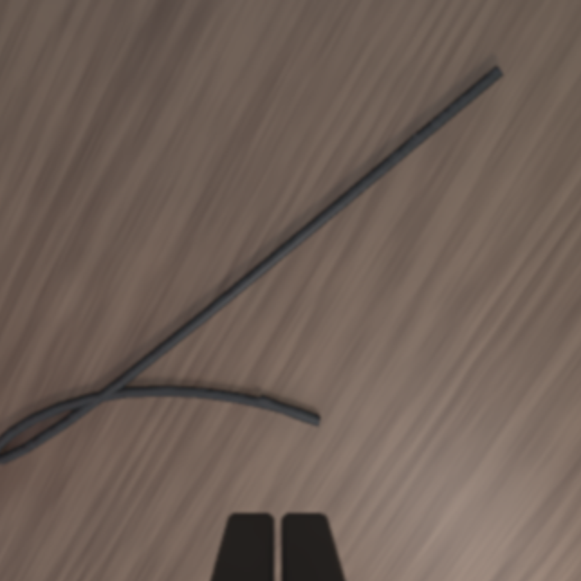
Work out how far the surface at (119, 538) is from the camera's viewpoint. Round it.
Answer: About 0.43 m from the camera.
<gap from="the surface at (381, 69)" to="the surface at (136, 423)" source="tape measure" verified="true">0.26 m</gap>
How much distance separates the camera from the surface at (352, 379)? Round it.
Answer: It's 0.45 m away.
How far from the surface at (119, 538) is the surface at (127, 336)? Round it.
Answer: Straight line: 0.14 m.
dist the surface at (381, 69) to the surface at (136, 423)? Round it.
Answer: From what you told me, 0.26 m.
